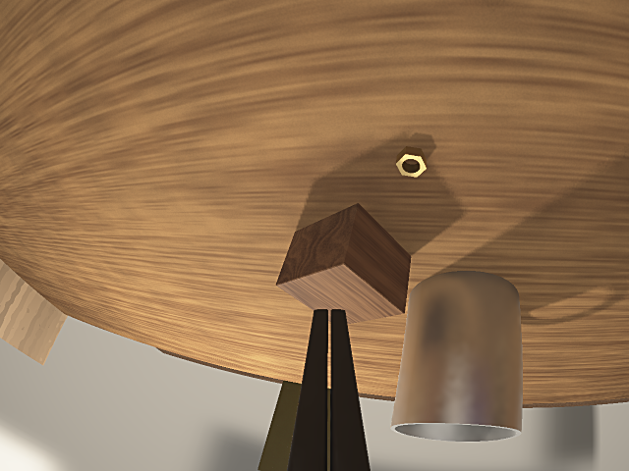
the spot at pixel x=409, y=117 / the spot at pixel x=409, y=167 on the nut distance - 2.7 cm.
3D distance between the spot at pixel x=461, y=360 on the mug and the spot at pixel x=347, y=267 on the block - 9 cm.
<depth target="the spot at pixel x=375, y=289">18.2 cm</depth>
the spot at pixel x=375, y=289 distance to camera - 18.2 cm.
